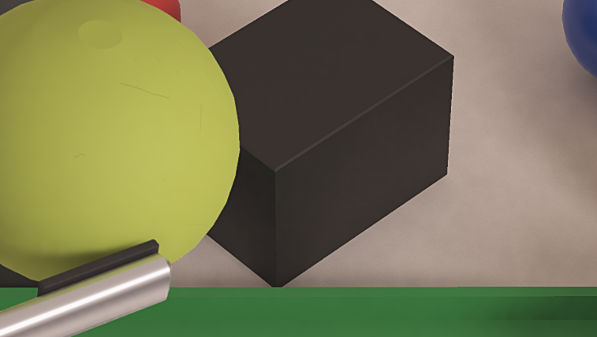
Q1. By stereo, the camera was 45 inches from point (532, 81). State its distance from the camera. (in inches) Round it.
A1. 45 inches

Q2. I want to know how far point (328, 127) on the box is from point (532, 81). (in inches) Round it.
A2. Approx. 7 inches

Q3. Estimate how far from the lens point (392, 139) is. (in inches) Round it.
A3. Approx. 41 inches

